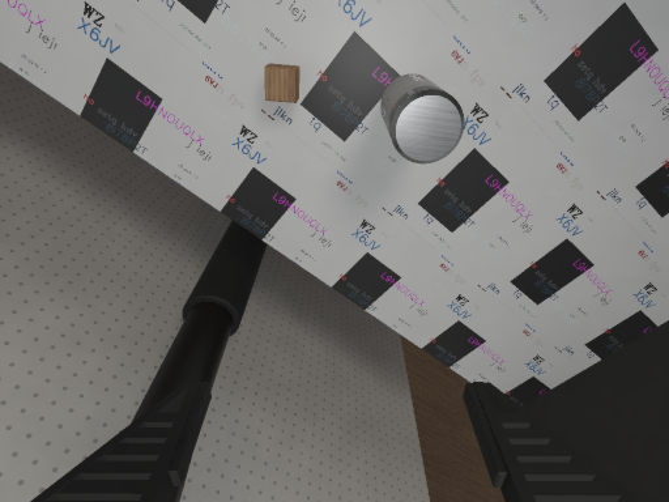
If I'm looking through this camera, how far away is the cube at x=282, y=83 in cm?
41 cm

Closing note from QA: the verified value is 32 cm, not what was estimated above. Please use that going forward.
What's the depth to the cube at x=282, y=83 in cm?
32 cm

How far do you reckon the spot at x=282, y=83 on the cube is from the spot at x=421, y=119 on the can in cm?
13 cm

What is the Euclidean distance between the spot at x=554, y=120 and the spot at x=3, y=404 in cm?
56 cm

